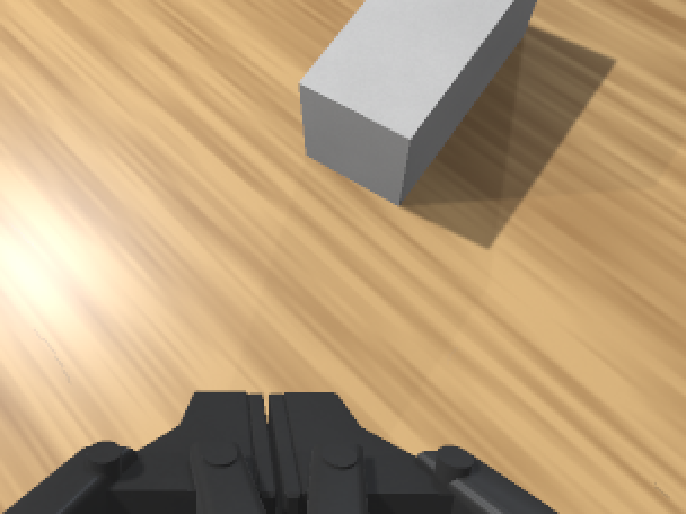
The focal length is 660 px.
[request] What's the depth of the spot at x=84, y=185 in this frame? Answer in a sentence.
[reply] The camera sees the spot at x=84, y=185 at a depth of 7.9 inches.
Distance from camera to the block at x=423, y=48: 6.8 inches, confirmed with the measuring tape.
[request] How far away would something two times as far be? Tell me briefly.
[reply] That comes to 13.6 inches.
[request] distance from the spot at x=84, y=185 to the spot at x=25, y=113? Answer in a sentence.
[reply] Taking depth into account, the spot at x=84, y=185 and the spot at x=25, y=113 are 1.6 inches apart.
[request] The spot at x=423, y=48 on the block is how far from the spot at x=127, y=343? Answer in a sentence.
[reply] As the crow flies, the spot at x=423, y=48 on the block to the spot at x=127, y=343 is 4.4 inches.
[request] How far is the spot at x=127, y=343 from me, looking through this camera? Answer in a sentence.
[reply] The spot at x=127, y=343 has a depth from the camera of 7.1 inches.
